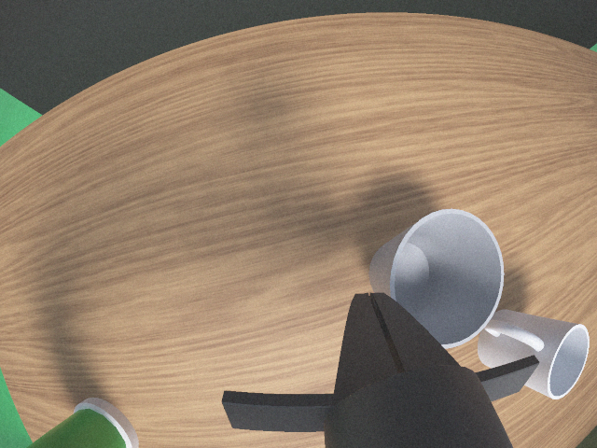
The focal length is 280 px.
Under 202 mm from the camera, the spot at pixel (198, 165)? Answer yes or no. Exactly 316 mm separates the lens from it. no
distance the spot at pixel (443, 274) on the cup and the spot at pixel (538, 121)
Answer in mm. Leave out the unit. 366
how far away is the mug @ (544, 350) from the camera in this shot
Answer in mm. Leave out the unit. 185
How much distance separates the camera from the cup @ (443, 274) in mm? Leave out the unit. 276
